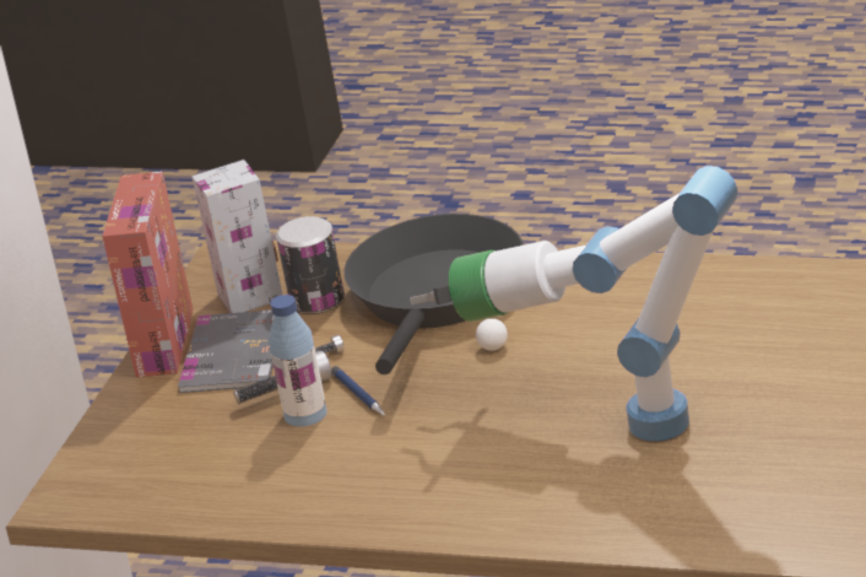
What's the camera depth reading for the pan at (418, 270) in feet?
13
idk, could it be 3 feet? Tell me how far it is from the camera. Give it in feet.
13
